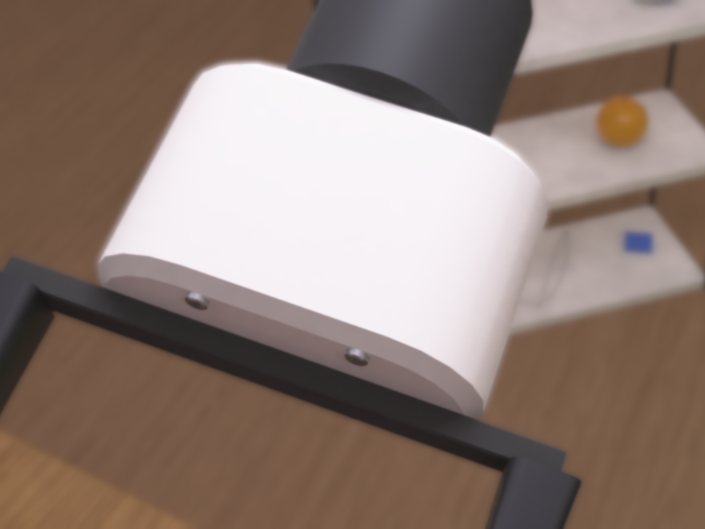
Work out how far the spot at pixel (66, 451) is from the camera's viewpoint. 159.9 cm
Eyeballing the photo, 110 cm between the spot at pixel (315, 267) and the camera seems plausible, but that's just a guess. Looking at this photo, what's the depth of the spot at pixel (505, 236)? 22 cm
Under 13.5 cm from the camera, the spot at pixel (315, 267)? No
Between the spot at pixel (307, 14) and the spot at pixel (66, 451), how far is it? 133.3 cm
